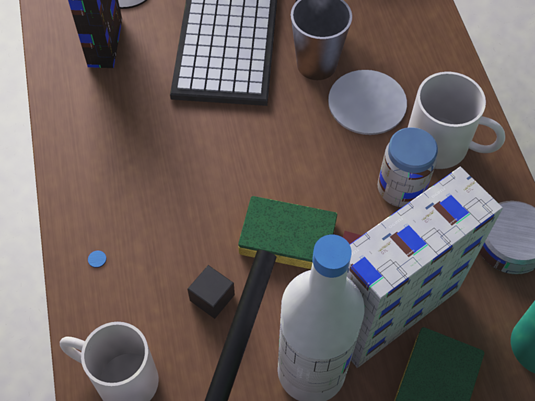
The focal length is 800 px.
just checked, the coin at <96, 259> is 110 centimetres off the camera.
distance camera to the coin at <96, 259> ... 110 centimetres
